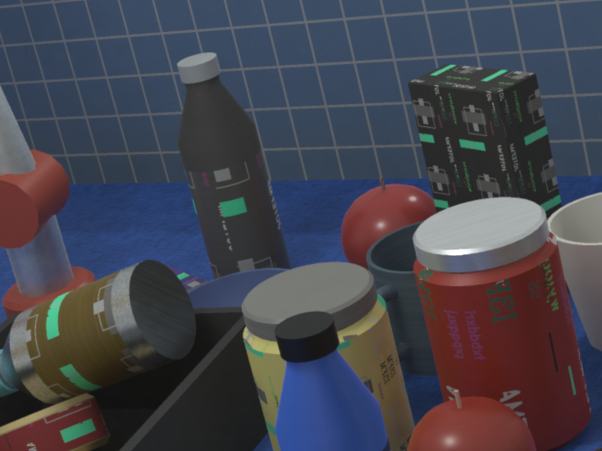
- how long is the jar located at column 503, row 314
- 128 mm
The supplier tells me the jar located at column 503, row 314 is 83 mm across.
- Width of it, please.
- 83 mm
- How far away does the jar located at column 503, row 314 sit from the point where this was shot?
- 1022 mm
